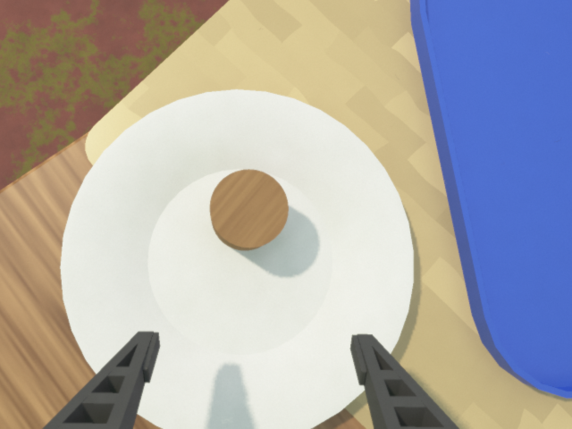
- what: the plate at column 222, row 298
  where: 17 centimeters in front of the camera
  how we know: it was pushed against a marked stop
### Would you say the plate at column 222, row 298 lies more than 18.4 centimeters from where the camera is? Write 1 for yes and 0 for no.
0

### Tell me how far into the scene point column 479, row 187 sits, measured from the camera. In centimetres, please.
Roughly 19.1 centimeters

